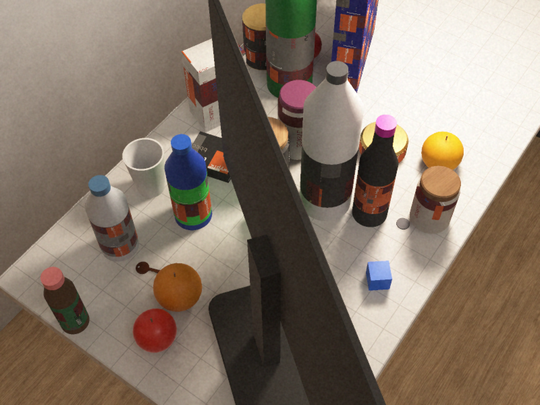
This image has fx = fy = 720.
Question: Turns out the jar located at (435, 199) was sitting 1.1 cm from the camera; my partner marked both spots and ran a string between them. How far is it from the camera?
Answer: About 1.117 metres, going by the photo. Is 1.1 cm a typo?

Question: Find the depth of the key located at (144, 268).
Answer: Approx. 1.161 metres

